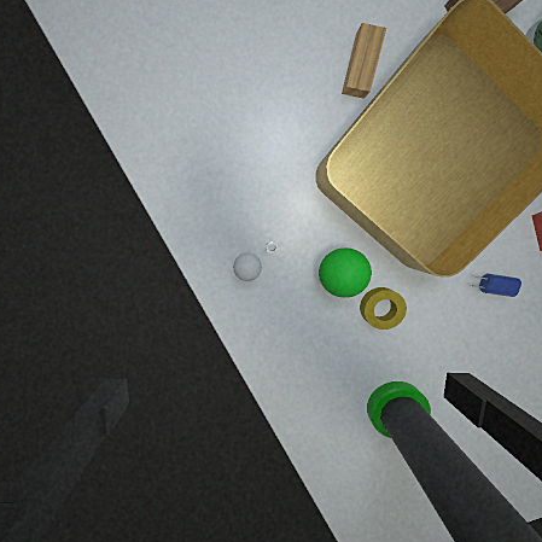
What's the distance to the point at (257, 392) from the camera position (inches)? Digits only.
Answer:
17.8
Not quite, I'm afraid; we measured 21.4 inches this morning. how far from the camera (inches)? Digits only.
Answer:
21.4
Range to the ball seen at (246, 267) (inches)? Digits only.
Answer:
17.8
